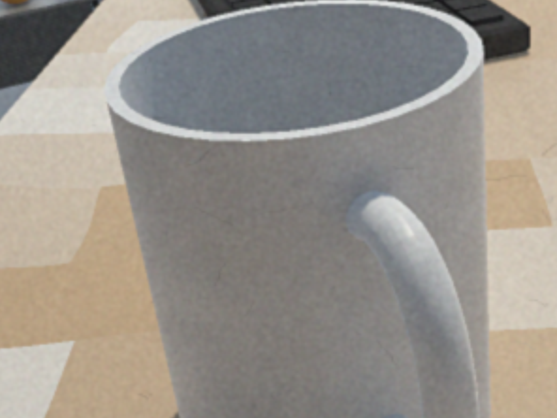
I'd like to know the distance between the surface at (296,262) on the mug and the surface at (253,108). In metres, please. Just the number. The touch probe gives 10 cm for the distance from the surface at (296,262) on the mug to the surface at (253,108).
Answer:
0.1
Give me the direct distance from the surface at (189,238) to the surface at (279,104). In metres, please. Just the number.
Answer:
0.094
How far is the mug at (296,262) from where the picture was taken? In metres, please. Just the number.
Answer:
0.254
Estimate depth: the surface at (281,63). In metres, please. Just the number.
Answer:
0.336
